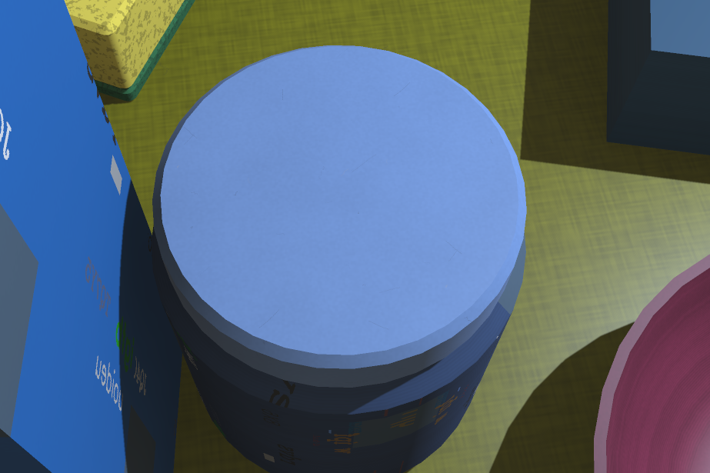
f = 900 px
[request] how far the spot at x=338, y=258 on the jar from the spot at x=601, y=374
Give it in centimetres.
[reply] about 12.3 cm
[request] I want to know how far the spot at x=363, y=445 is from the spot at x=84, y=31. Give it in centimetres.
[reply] about 15.8 cm
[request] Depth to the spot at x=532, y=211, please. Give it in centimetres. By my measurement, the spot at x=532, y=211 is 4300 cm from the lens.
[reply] I think there's been a mix-up: it looks like 29.1 cm, not 4300 cm.
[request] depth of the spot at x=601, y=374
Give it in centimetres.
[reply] about 26.6 cm
